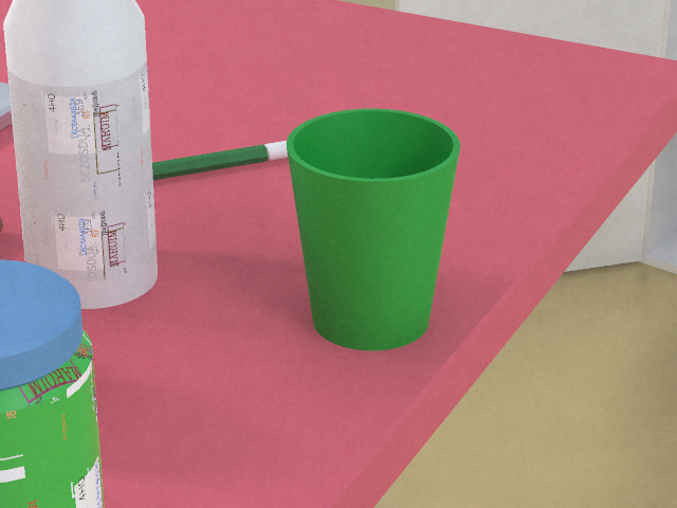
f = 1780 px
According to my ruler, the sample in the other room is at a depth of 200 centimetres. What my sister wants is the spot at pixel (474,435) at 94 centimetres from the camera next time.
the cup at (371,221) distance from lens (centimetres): 76.3
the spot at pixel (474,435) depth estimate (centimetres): 185.6
